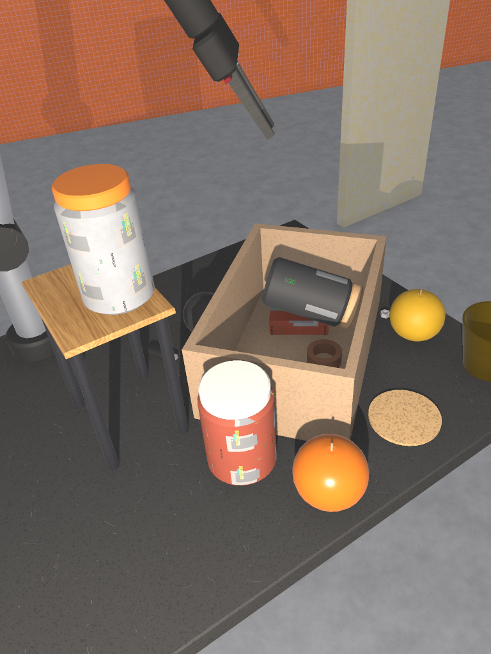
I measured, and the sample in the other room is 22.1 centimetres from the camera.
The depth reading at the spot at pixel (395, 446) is 67.9 centimetres.
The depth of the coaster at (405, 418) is 70.7 centimetres.
